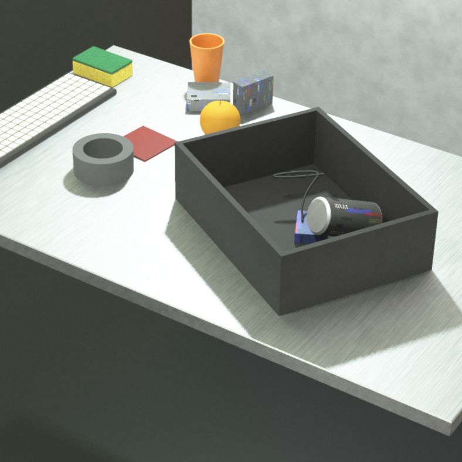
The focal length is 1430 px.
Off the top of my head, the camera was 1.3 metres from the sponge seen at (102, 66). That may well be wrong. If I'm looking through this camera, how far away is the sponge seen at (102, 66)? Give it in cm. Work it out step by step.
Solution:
Real size ≈ 12.5 cm
Edges: (75, 56), (130, 76)
Size in the image = √((130 − 75)² + (76 − 56)²) = 59 px
Distance from the camera = focal length × real size ÷ size in the image = 1430 × 12.5 ÷ 59 = 303.0 cm
